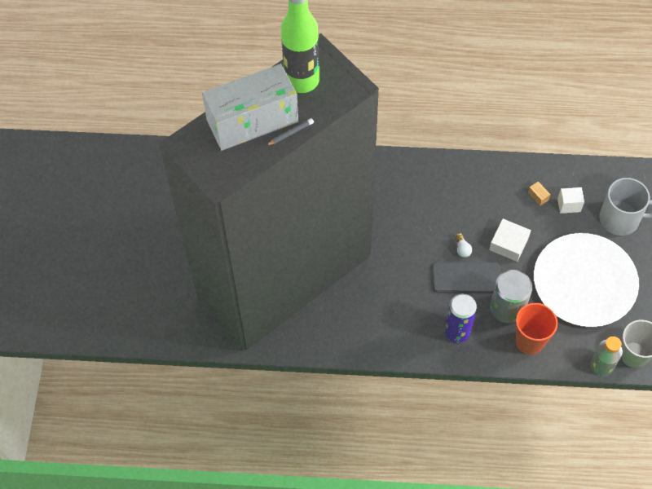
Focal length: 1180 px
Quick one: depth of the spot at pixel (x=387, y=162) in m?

About 2.66 meters

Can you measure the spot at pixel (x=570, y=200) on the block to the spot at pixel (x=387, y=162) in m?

About 0.41 meters

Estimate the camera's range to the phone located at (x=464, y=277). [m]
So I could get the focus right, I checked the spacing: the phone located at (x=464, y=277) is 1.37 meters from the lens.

1.37 meters

